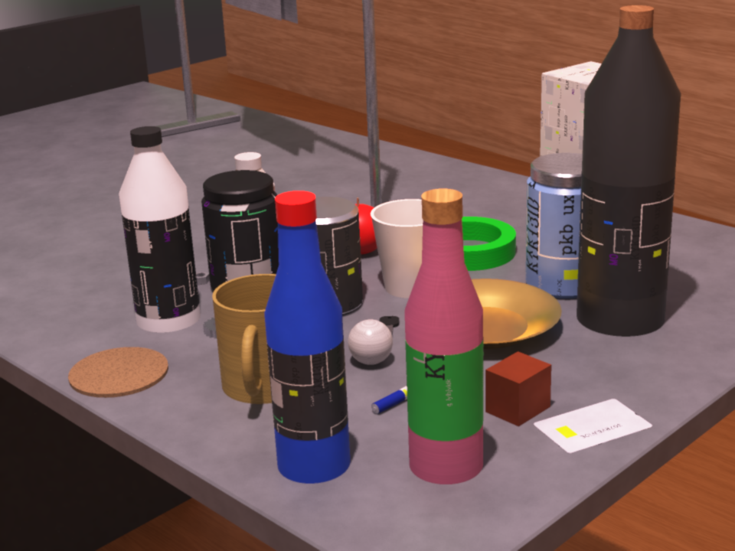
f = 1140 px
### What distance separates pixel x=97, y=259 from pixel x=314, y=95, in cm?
They're about 439.4 cm apart.

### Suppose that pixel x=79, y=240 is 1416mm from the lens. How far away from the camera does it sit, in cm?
According to the information above, 141.6 cm.

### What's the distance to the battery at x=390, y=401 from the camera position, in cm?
100.5 cm from the camera.

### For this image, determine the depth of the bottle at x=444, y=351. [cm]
The camera is 85.1 cm from the bottle at x=444, y=351.

